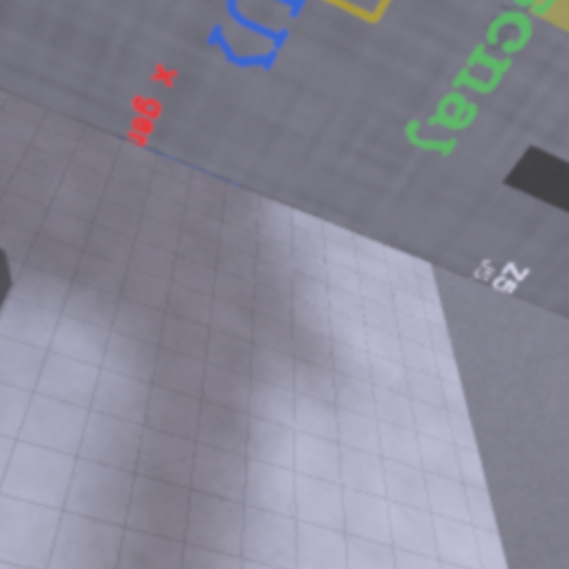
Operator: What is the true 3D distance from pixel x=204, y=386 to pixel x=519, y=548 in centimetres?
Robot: 125.8 centimetres
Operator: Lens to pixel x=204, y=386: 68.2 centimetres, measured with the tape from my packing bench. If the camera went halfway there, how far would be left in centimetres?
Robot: 34.1 centimetres
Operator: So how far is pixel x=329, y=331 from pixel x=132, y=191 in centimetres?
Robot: 25.5 centimetres
